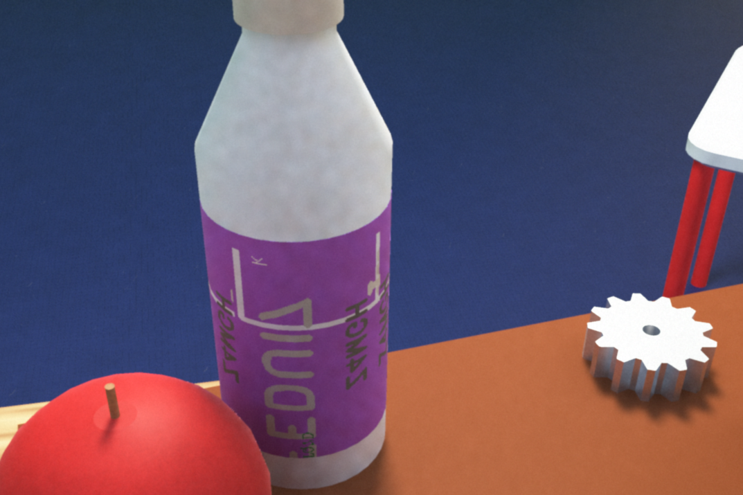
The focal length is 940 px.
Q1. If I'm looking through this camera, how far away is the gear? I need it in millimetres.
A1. about 361 millimeters

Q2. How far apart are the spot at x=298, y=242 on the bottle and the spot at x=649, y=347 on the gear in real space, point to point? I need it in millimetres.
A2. about 164 millimeters

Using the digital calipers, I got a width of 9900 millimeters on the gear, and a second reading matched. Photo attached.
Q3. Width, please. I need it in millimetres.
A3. Roughly 48 millimeters. The 9900 millimeters figure must have the wrong number or unit.

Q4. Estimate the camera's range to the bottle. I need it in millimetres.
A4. about 265 millimeters

